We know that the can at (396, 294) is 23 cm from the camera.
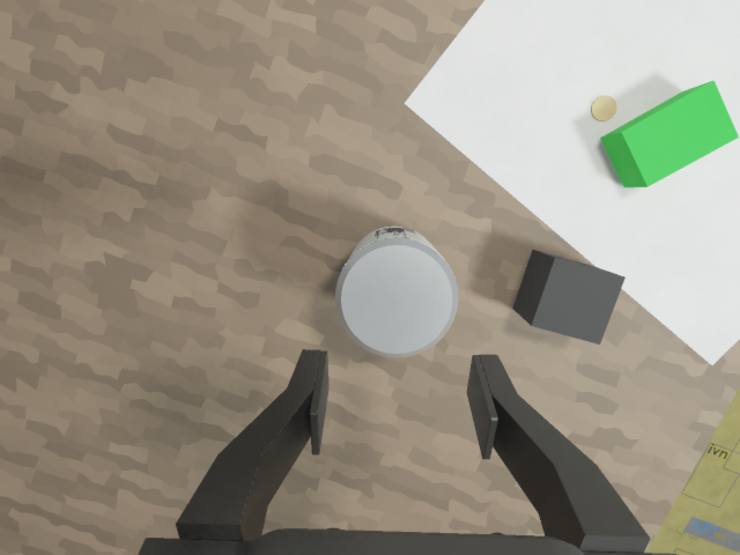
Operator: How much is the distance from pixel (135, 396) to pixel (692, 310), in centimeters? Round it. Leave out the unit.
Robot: 40
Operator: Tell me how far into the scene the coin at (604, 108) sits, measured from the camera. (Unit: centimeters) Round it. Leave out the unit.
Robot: 30
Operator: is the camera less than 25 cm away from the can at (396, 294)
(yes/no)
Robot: Yes.
